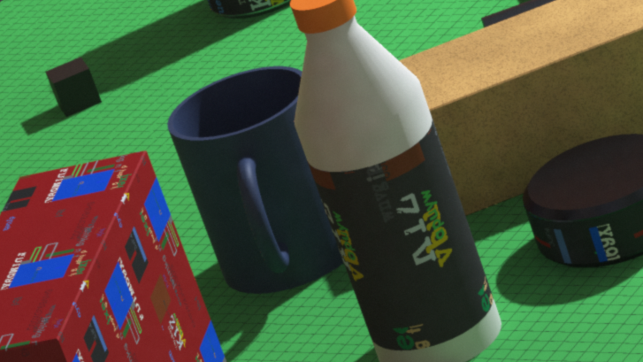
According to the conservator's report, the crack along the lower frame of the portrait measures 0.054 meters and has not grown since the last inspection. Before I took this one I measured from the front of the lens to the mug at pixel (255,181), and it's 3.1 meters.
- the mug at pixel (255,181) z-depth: 3.1 meters
